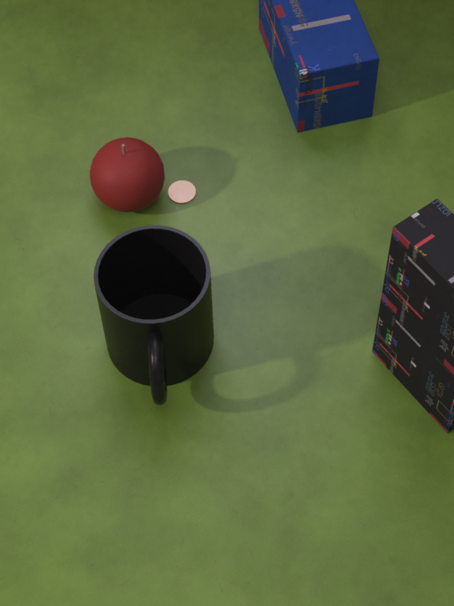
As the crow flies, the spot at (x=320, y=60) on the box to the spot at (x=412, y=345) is 266 mm.
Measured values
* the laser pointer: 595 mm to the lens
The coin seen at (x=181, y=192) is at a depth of 1034 mm.
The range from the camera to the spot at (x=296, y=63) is 1010 mm.
